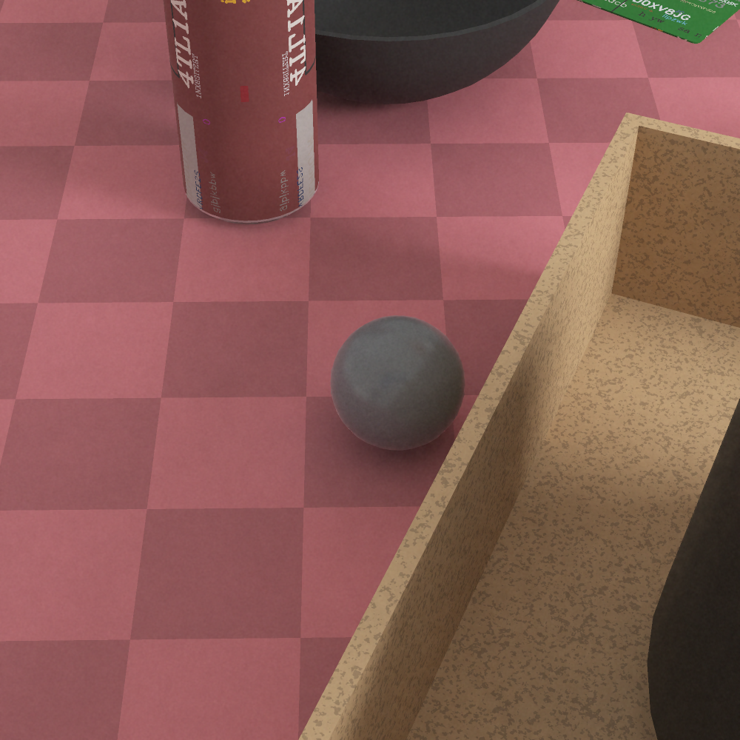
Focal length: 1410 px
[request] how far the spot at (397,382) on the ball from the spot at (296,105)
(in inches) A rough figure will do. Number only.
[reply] 5
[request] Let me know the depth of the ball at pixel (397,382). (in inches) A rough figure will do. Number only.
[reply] 17
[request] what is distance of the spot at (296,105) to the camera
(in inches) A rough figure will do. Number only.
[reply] 20
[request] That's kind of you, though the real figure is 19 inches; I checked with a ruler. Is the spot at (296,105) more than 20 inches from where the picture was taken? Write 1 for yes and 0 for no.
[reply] 0
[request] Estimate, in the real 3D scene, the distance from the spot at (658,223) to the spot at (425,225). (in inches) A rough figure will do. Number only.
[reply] 4
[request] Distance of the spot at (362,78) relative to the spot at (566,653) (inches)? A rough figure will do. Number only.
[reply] 10
